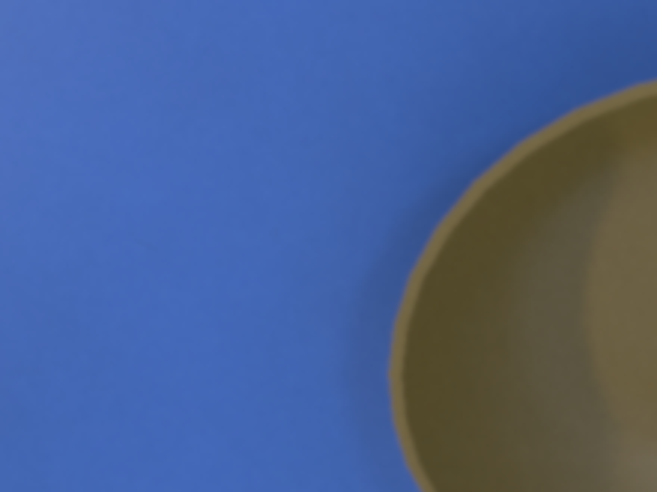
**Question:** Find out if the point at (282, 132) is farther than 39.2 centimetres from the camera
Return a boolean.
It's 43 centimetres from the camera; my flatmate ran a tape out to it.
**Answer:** True.

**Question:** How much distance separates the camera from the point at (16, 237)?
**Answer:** The range from the camera to the point at (16, 237) is 45.7 centimetres.

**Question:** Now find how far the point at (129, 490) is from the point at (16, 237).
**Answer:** The straight-line distance between the point at (16, 237) and the point at (129, 490) is 11.5 centimetres.

